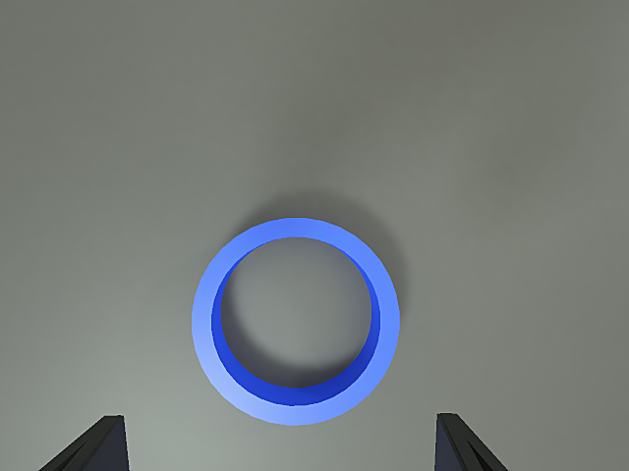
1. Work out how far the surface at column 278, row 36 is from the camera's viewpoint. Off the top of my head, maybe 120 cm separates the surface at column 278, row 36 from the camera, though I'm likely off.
22.5 cm.
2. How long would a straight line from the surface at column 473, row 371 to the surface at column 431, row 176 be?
10.2 cm.
